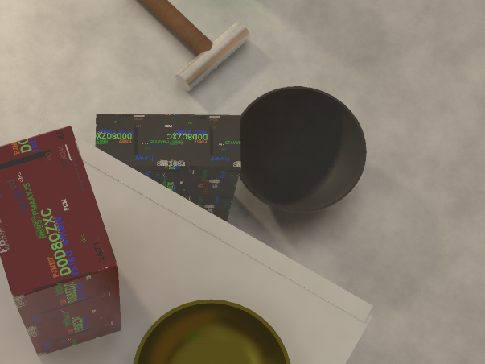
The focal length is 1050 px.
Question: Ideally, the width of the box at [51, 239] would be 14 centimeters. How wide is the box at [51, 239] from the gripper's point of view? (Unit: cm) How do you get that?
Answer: Depth: about 65.7 cm
Opposite edges: (1, 256), (103, 224)
Size in pixels = sqrt((103 - 1)^2 + (256 - 224)^2) = 107 px
True size = depth * size in pixels / focal length = 65.7 * 107 / 1050 = 6.7 cm
